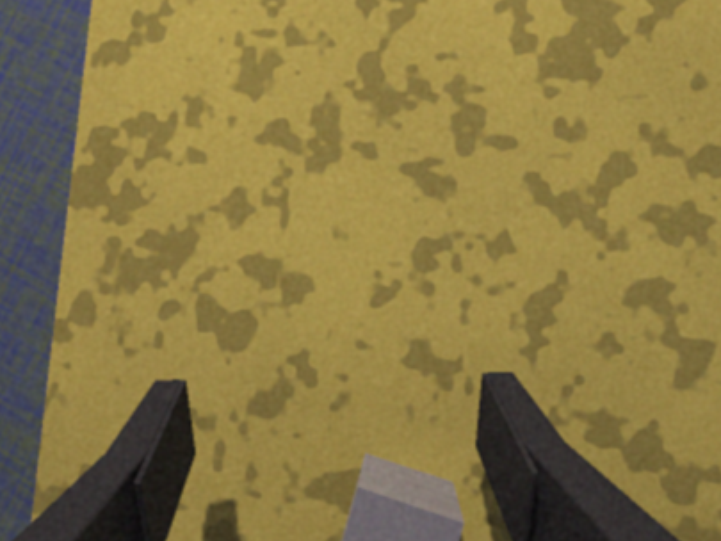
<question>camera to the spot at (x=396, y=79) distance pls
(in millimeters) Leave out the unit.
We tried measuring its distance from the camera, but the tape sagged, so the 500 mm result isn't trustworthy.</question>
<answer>143</answer>
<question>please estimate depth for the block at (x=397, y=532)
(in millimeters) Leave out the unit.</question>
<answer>116</answer>
